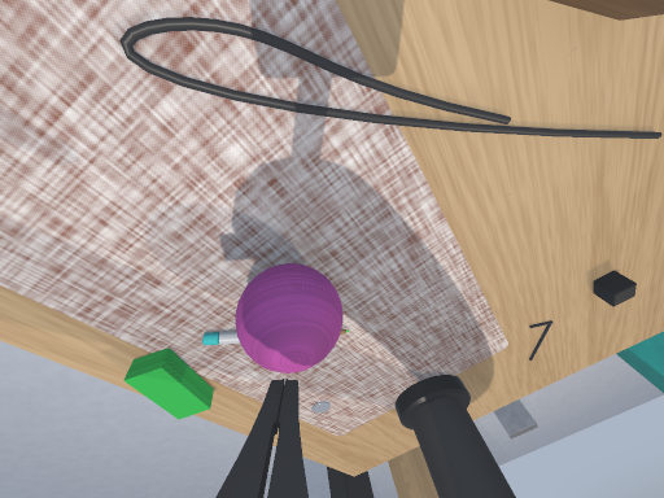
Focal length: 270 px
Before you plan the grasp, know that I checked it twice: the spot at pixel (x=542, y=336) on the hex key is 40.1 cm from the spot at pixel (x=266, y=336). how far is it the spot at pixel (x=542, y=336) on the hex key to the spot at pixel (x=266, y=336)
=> 40.1 cm.
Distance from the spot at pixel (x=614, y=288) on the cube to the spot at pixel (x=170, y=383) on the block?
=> About 49.2 cm.
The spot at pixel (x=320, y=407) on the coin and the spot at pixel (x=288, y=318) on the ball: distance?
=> About 26.4 cm.
